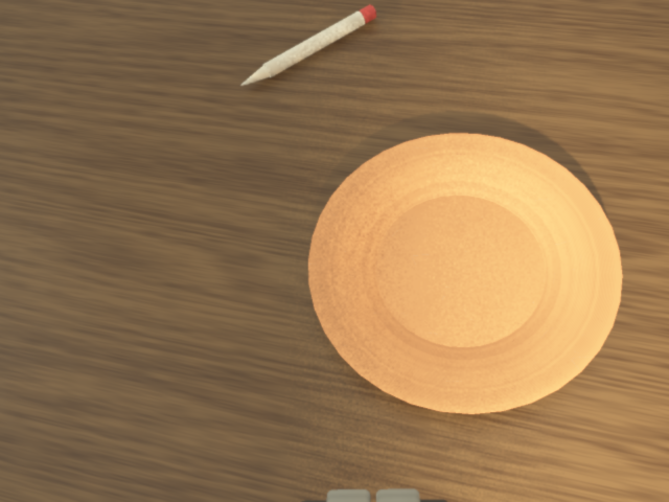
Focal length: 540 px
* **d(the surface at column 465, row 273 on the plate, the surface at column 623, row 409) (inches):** 4
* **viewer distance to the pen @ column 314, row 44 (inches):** 16
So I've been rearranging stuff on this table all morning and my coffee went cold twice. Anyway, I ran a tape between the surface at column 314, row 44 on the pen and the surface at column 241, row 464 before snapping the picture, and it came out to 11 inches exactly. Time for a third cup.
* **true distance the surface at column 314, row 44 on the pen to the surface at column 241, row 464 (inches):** 11
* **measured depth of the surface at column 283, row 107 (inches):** 15
